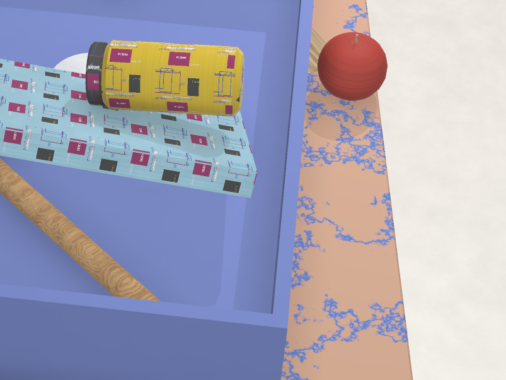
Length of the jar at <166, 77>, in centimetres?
14.9
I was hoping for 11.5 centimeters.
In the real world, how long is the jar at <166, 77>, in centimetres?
14.9
